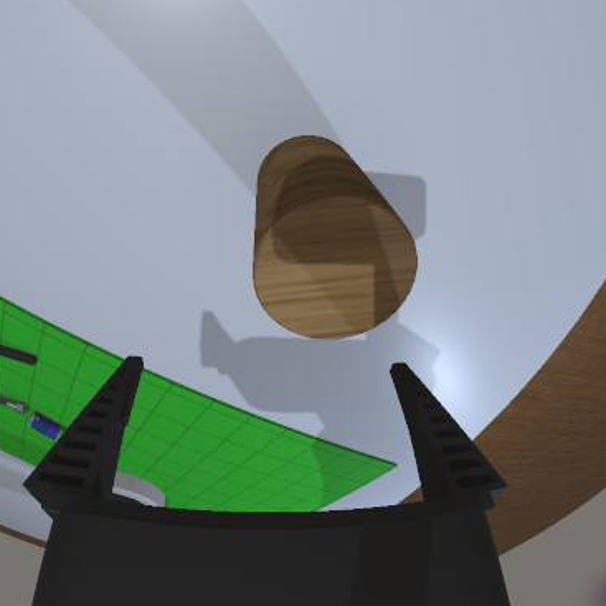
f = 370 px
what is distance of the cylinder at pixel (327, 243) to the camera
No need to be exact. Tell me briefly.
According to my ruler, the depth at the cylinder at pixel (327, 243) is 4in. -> Based on your figure, 4in.
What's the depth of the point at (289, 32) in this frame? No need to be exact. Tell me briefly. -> 5in.
